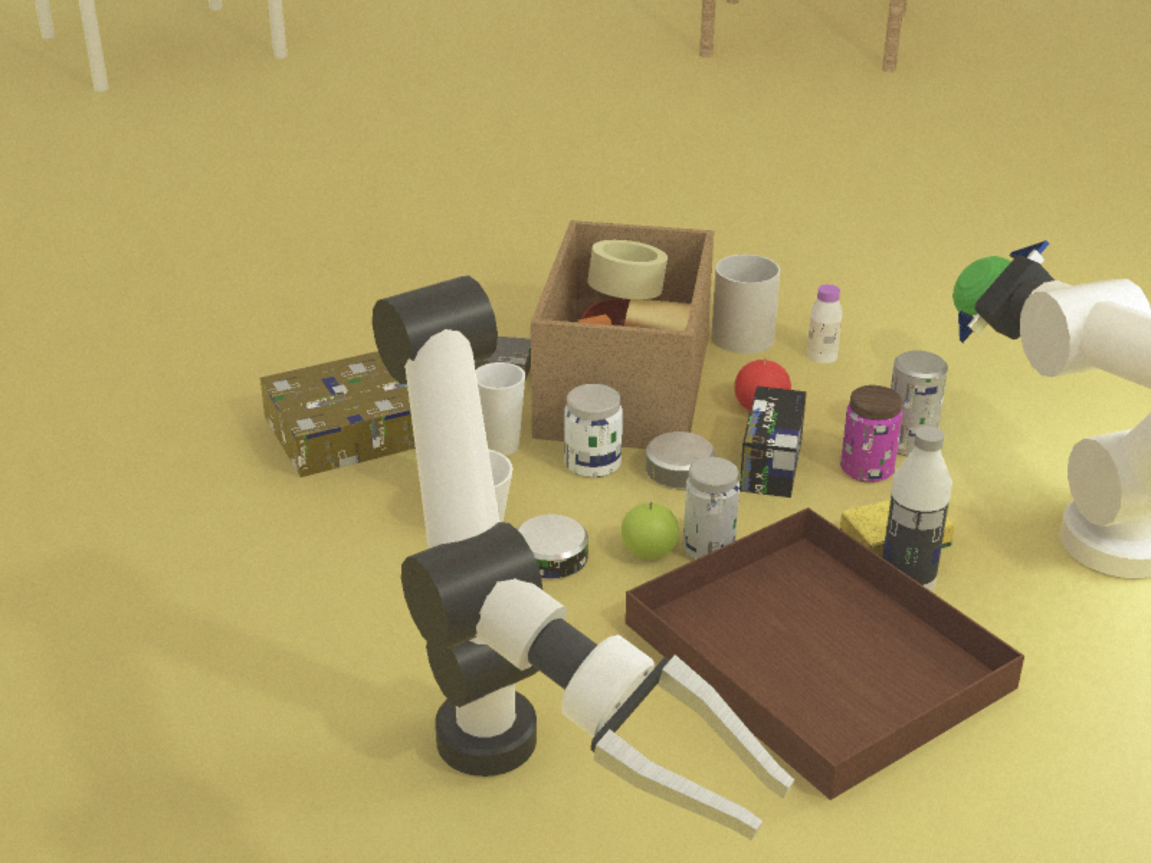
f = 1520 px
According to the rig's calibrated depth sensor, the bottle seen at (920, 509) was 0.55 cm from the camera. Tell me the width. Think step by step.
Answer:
0.55 cm can't be right, so I'll go by the picture.
Depth ≈ 163.7 cm
Edge pixels: (891, 501), (947, 511)
Apparent size = √((947 − 891)² + (511 − 501)²) = 57 px
Actual size = depth × apparent size / focal length = 163.7 × 57 / 1520 = 6.1 cm
